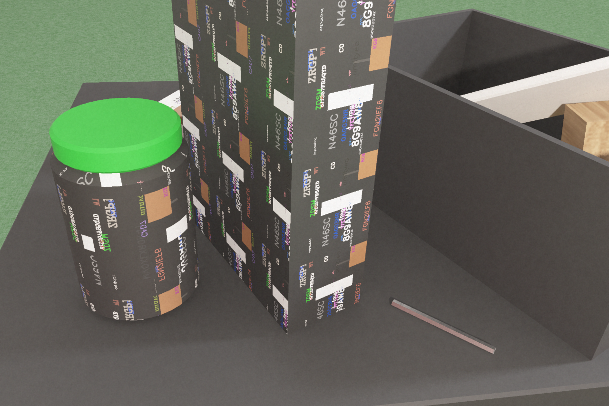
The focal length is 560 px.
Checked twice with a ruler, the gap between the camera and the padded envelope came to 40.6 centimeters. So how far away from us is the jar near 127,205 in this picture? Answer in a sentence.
Along the camera's viewing axis, the jar near 127,205 is 30.3 centimeters out.
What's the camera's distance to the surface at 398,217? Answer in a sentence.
Seen from the camera, the surface at 398,217 lies at a depth of 45.6 centimeters.
